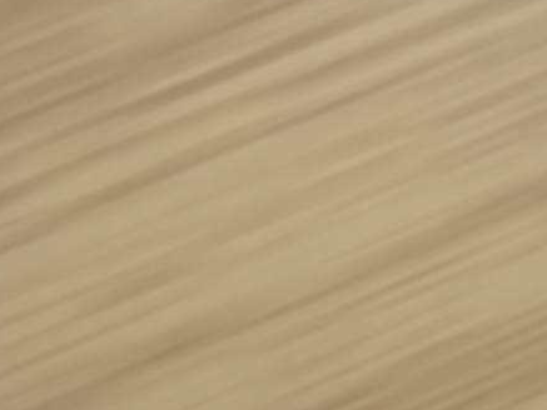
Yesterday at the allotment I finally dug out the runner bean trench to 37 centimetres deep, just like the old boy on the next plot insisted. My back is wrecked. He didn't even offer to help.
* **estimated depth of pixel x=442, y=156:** 13.1 centimetres
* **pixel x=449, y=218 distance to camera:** 13.2 centimetres
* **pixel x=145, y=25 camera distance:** 12.7 centimetres
